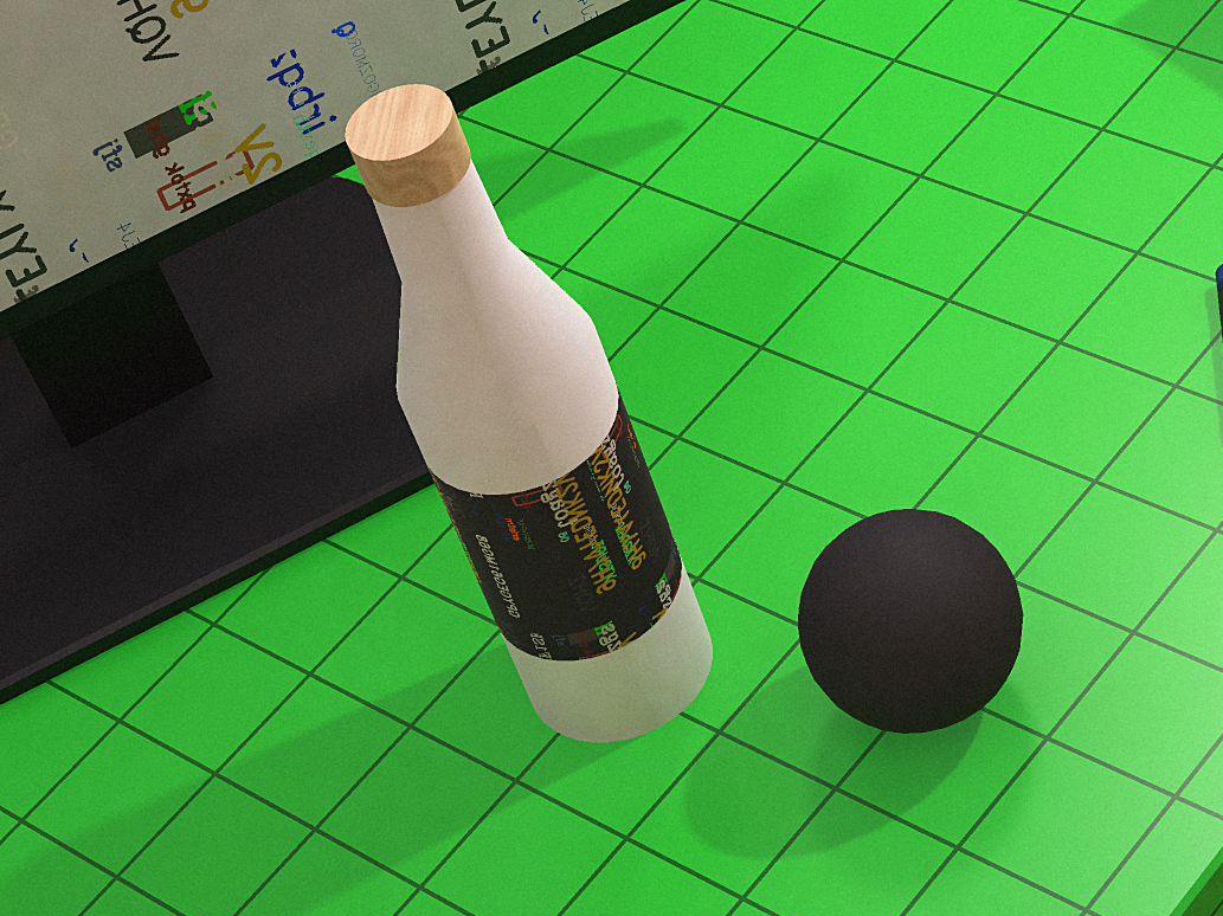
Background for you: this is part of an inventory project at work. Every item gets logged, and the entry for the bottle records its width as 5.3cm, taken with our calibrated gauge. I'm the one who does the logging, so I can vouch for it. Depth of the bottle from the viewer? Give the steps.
True size = 5.3 cm (your figure)
Edge pixels: (422, 452), (611, 370)
Apparent size = √((611 − 422)² + (452 − 370)²) = 206 px
Focal length ≈ 3510 px
Distance = focal length × true size ÷ apparent size = 3510 × 5.3 ÷ 206 = 90.3 cm
